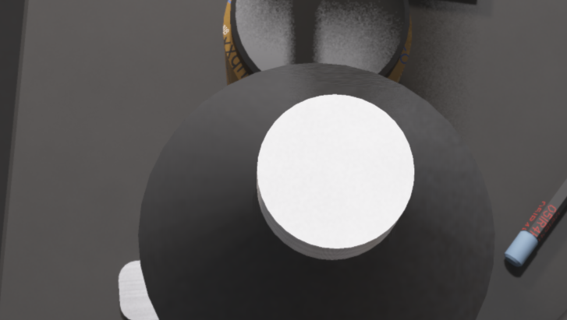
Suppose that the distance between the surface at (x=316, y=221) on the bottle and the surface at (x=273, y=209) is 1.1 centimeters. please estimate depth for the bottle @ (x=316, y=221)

34.2 centimeters.

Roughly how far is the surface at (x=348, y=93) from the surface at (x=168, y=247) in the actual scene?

7.2 centimeters.

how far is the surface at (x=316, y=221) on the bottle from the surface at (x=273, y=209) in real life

1.1 centimeters.

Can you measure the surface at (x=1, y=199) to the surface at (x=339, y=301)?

121.6 centimeters.

